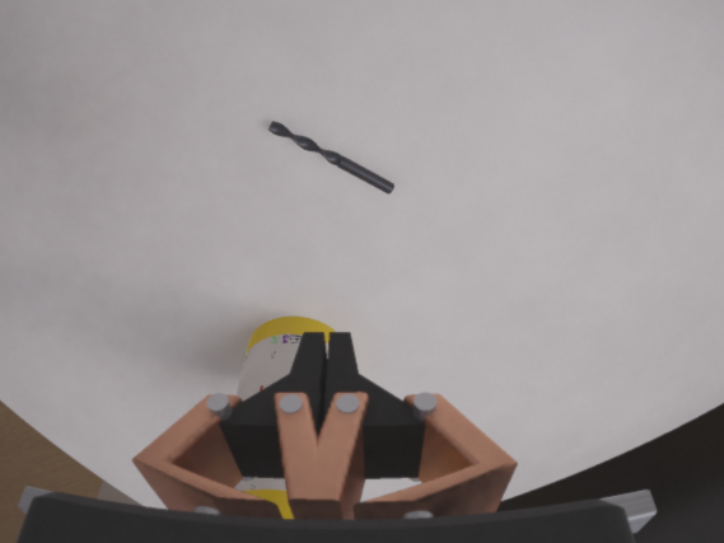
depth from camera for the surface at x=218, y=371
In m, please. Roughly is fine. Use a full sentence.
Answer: The surface at x=218, y=371 is at a depth of 0.29 metres.
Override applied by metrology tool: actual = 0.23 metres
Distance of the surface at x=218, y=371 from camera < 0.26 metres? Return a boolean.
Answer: True
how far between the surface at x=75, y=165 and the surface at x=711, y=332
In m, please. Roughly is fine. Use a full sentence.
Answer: The Euclidean distance from the surface at x=75, y=165 to the surface at x=711, y=332 measures 0.34 metres.
